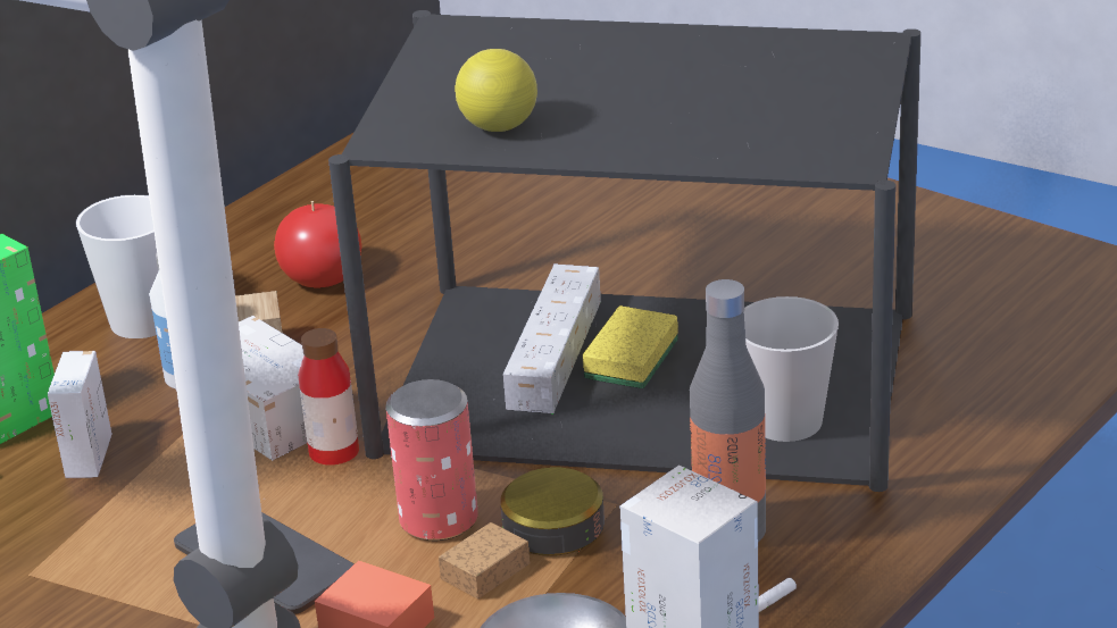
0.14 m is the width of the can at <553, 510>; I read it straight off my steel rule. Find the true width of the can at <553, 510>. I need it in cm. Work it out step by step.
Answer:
True size = 14.0 cm, as given
So the width is 14.0 cm.
